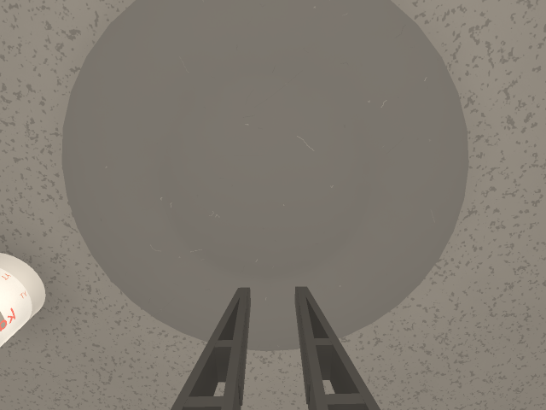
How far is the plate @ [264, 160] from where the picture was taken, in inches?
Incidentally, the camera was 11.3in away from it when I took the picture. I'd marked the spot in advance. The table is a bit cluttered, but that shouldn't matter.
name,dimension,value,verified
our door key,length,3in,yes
11.3in
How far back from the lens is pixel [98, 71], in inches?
9.6in
